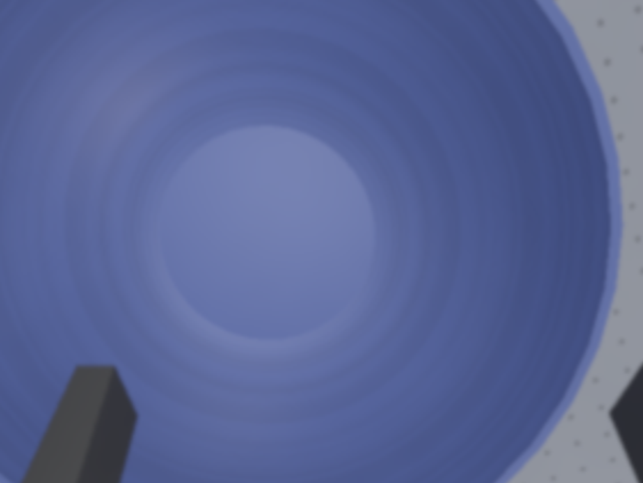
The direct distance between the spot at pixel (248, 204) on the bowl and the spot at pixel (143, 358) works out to 0.067 m.
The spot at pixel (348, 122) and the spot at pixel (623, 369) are 0.148 m apart.
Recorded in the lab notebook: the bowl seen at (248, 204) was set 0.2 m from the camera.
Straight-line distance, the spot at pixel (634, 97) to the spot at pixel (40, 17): 0.193 m.
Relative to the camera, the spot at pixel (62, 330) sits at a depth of 0.181 m.
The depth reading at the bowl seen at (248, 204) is 0.2 m.
